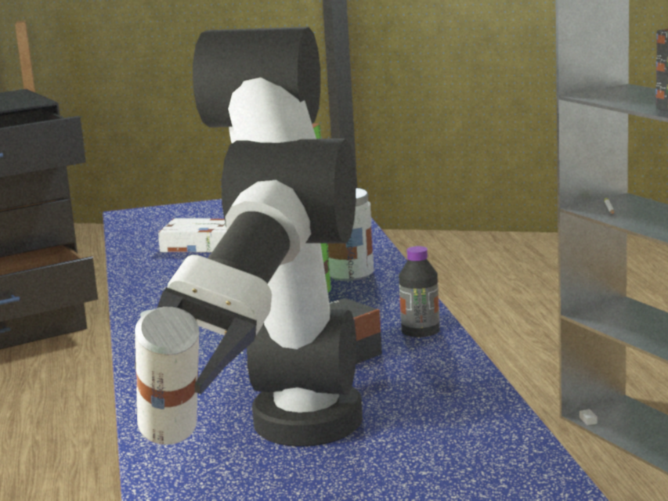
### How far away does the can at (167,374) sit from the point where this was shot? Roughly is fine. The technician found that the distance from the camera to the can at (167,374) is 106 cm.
106 cm

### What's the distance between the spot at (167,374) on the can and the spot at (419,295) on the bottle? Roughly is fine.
83 cm

